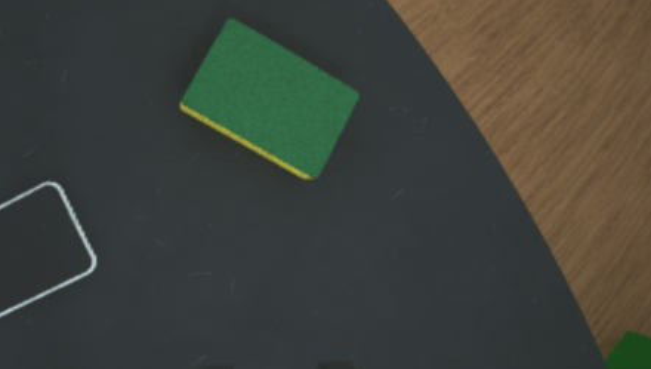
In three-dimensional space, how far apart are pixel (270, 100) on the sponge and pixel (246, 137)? 3 cm
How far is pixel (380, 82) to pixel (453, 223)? 13 cm
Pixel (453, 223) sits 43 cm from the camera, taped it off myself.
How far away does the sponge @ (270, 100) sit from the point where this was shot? 35 cm
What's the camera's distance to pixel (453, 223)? 43 cm
